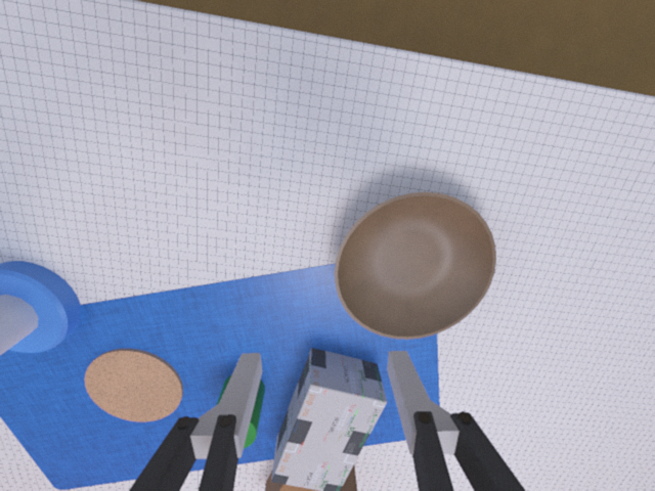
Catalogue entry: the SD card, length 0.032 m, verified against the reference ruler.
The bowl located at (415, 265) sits 0.292 m from the camera.
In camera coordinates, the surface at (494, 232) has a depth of 0.288 m.
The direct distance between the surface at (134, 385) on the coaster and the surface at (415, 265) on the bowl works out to 0.325 m.
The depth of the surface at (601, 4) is 0.903 m.
